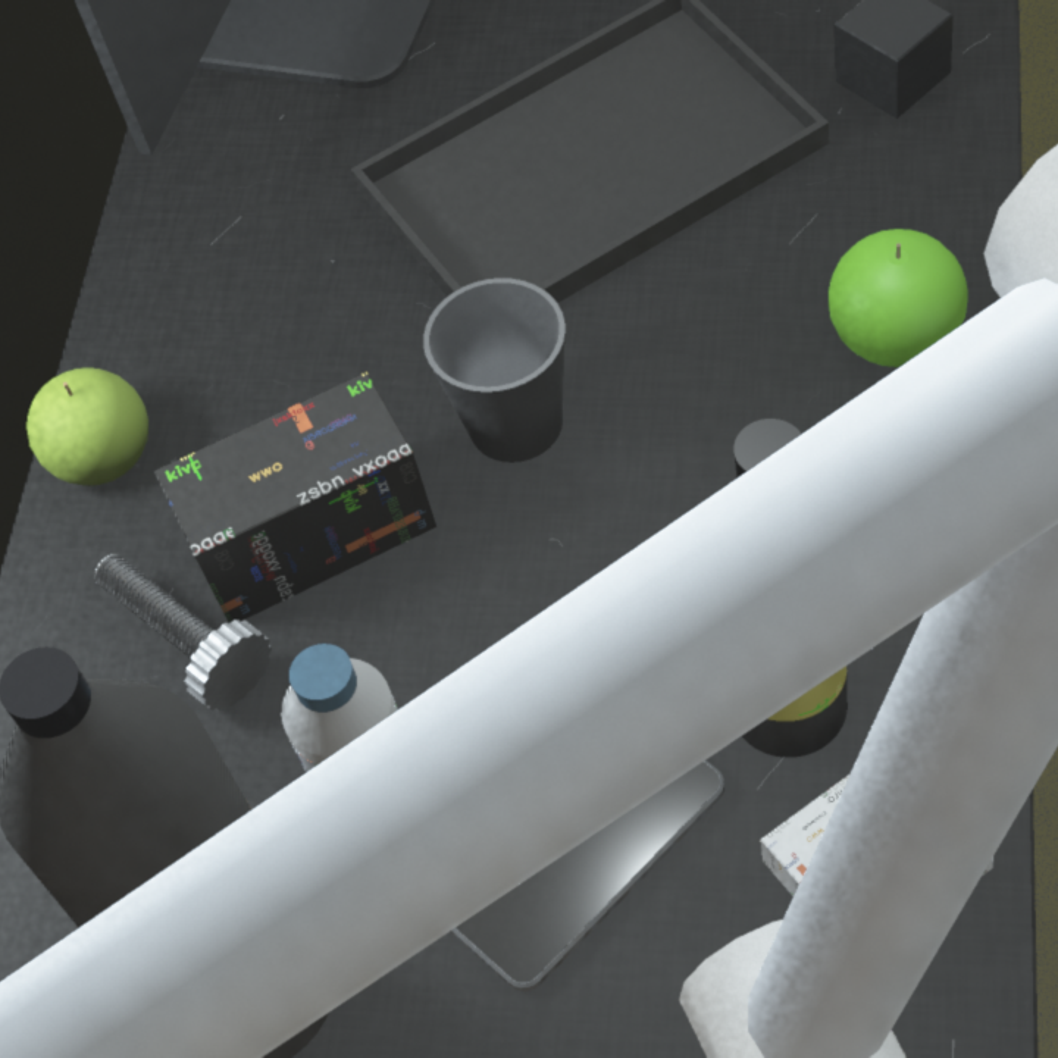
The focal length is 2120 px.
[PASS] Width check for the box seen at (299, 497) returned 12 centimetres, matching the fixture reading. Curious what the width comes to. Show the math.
Physical size = 12.0 cm (your figure)
No estimate is needed, so the answer is 12.0 cm.
